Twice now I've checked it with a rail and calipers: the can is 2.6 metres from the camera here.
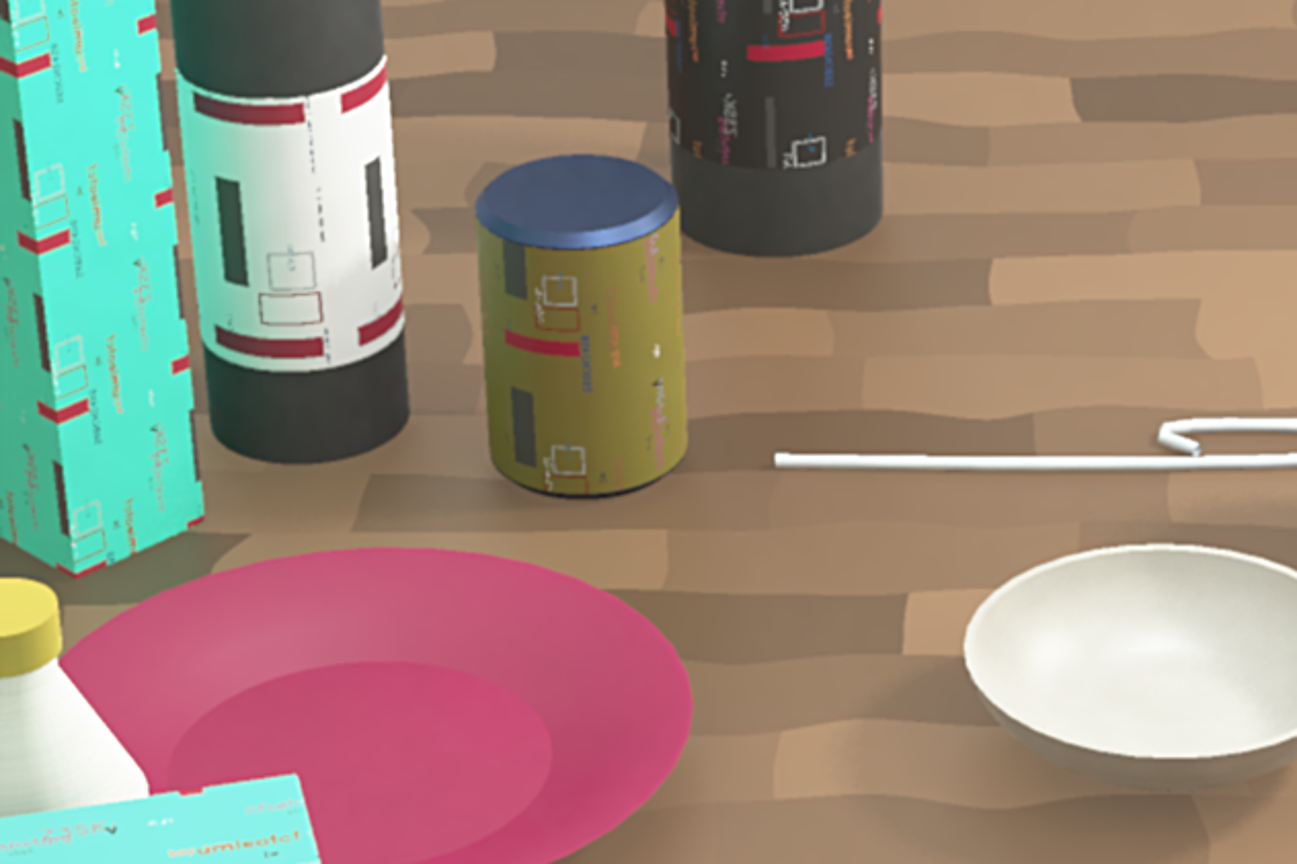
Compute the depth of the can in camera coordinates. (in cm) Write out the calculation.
Depth: about 260.0 cm (as stated)
There's nothing to calculate: the depth is 260.0 cm.
